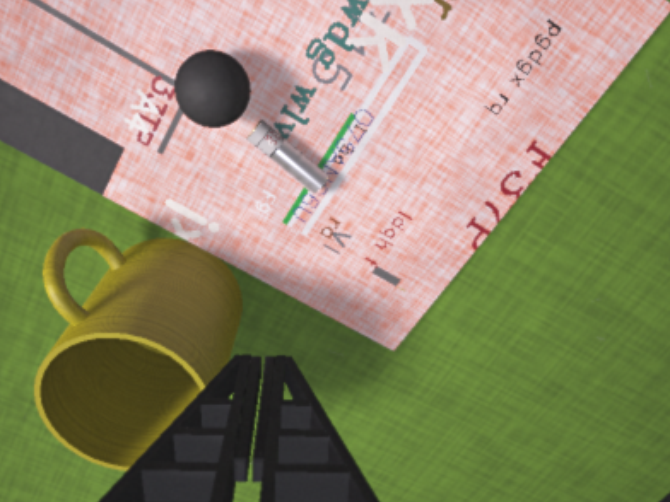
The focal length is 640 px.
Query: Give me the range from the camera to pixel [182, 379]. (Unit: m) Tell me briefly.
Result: That's 0.413 m.
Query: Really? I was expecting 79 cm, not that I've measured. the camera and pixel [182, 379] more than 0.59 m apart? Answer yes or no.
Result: no
